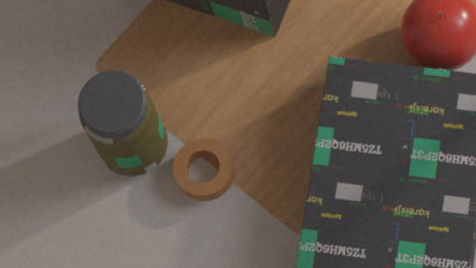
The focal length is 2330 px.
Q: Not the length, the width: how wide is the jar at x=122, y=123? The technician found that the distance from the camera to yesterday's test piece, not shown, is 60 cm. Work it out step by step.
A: Depth ≈ 207.8 cm
Edge pixels: (90, 139), (154, 107)
Size in pixels = √((154 − 90)² + (139 − 107)²) = 72 px
True size = depth × size in pixels ÷ focal length = 207.8 × 72 ÷ 2330 = 6.4 cm
